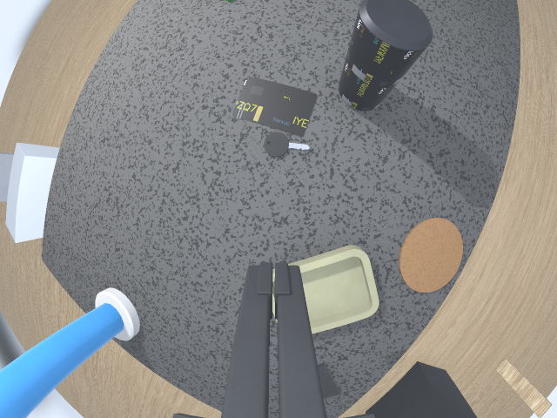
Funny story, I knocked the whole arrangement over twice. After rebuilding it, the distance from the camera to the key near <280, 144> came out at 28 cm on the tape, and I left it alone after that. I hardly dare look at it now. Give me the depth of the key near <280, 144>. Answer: 28 cm
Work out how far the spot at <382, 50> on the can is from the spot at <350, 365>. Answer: 39.5 cm
